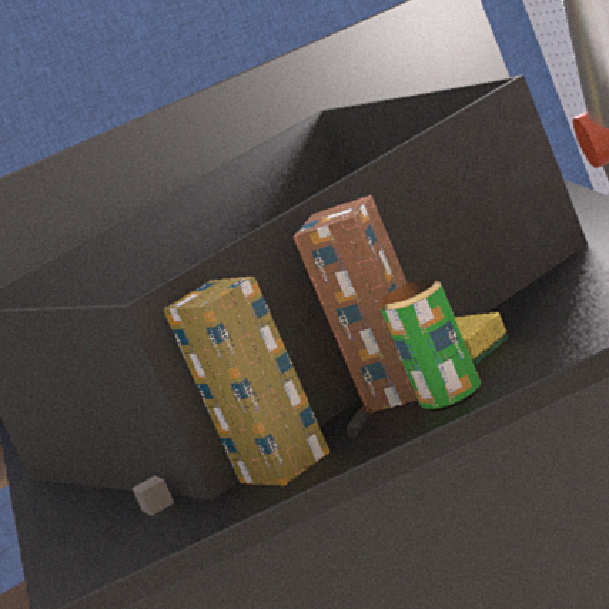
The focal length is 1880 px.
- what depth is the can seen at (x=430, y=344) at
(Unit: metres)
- Roughly 1.88 m
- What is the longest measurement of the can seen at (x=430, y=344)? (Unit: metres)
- Roughly 0.13 m
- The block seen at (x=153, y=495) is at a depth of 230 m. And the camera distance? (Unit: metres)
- About 1.94 m, going by the photo. Is 230 m a typo?
